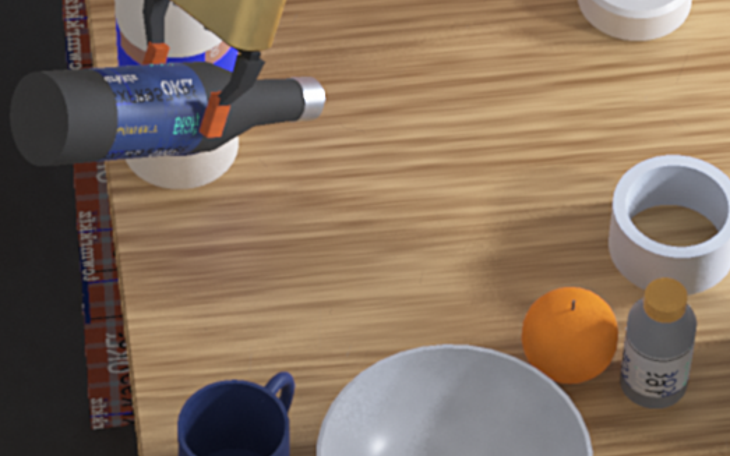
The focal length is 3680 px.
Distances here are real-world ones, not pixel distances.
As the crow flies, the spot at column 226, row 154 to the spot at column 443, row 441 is 29 centimeters.
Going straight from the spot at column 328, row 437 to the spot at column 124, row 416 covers 121 centimeters.
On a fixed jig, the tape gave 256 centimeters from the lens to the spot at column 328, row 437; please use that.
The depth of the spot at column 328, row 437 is 256 centimeters.
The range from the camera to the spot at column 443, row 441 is 262 centimeters.
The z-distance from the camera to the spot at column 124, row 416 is 375 centimeters.
